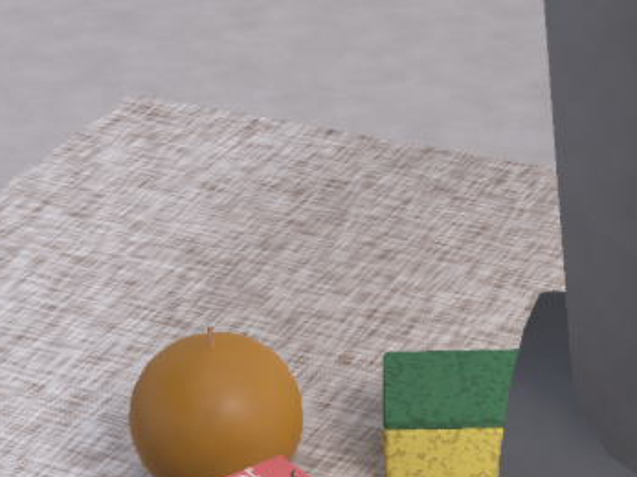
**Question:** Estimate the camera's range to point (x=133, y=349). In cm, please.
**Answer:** The depth is 126.8 cm.

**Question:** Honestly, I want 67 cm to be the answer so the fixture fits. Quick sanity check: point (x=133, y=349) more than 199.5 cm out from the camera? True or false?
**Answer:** false

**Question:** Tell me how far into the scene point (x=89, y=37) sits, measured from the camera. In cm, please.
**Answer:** Roughly 385 cm.

